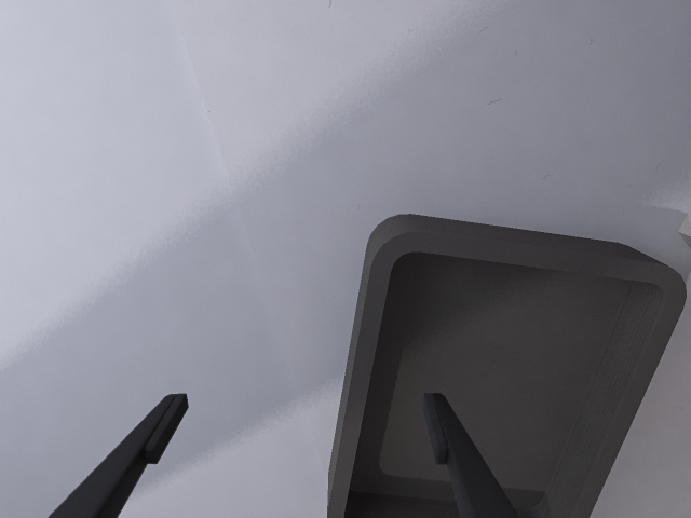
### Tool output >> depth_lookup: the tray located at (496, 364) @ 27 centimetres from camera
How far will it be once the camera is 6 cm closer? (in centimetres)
21

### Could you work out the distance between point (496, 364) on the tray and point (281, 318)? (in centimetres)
13.5

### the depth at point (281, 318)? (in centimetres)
26.2

